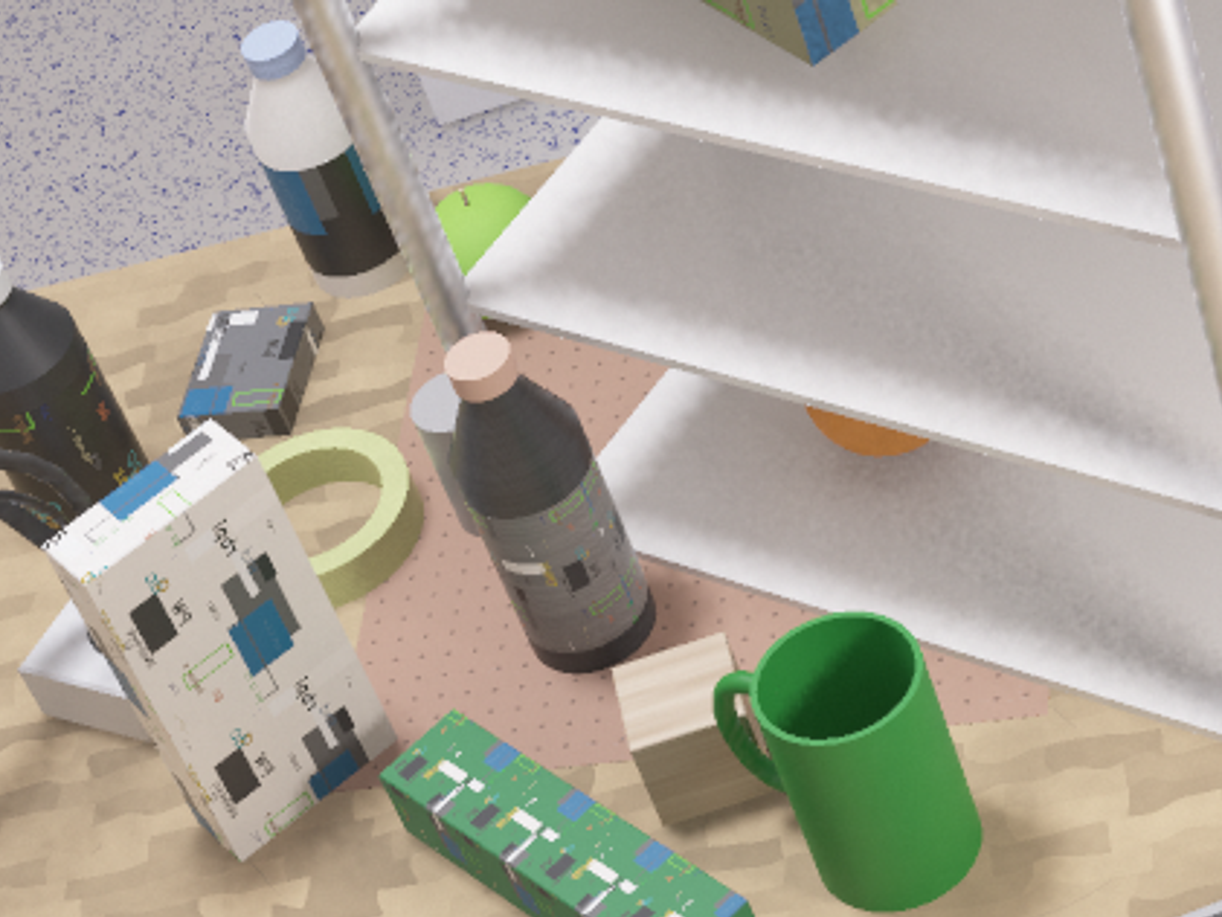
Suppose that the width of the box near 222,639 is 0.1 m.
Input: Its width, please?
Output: 0.1 m.
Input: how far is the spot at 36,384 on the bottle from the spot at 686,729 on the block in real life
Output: Approx. 0.4 m.
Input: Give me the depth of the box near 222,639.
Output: Approx. 1.8 m.
